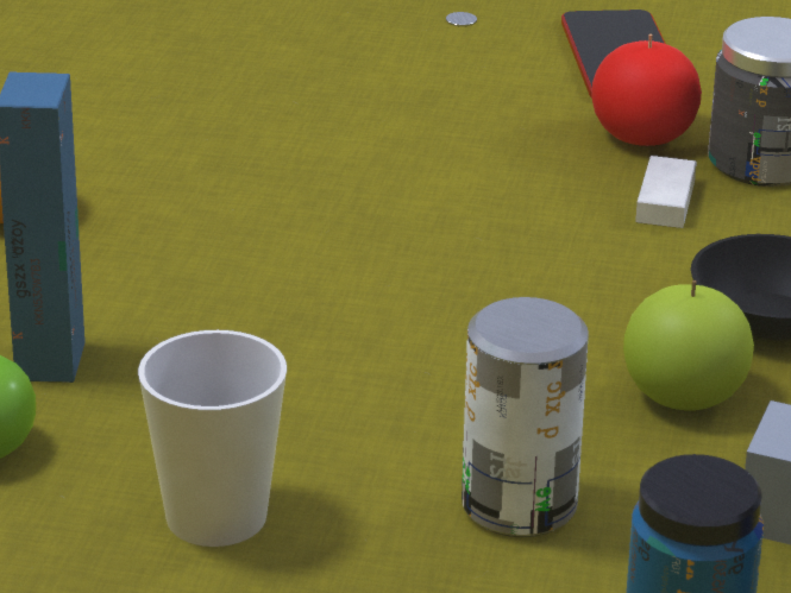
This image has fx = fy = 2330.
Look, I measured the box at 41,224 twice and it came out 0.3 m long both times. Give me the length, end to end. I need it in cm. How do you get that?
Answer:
Real size: about 30.0 cm (given)
No estimate is needed, so the answer is 30.0 cm.
